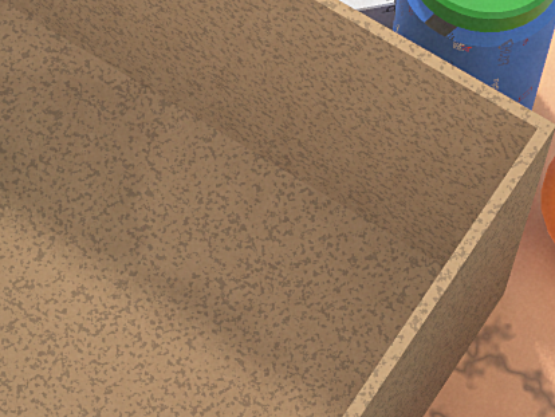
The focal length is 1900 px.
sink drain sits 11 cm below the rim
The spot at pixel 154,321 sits 85.7 cm from the camera.
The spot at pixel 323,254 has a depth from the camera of 87.1 cm.
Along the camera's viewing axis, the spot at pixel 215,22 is 80.2 cm out.
